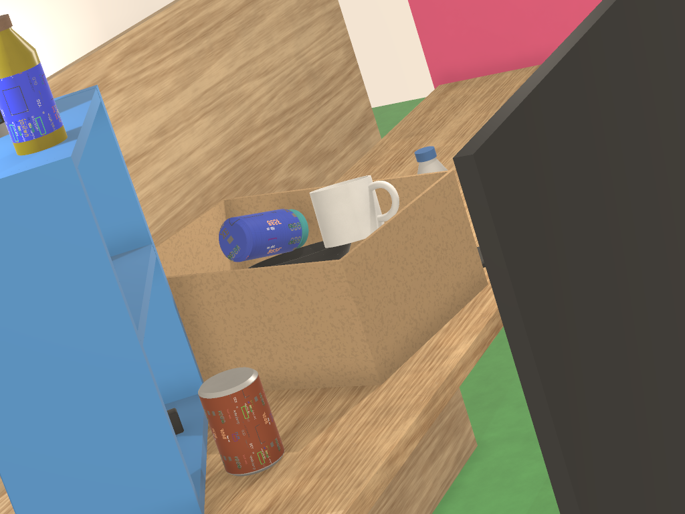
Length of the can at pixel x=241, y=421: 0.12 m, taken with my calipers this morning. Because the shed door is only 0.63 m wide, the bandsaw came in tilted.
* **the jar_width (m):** 0.06
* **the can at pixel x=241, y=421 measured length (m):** 0.12
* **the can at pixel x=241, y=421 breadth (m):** 0.07
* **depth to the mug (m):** 2.37
